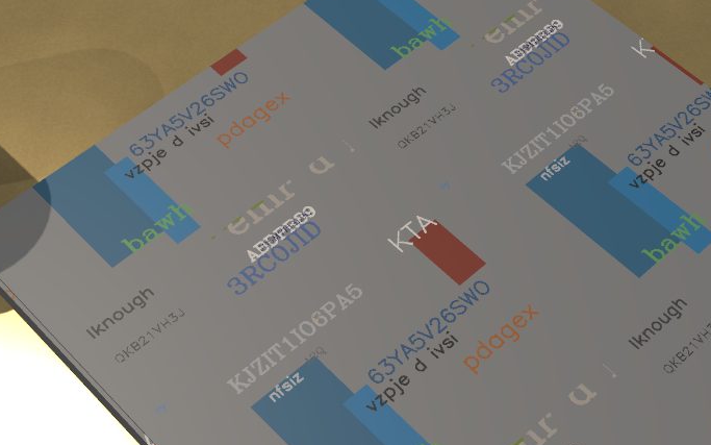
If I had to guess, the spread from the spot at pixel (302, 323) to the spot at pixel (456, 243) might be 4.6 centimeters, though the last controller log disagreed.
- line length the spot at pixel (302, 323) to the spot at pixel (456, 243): 4.2 centimeters
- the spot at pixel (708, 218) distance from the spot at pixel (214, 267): 11.8 centimeters
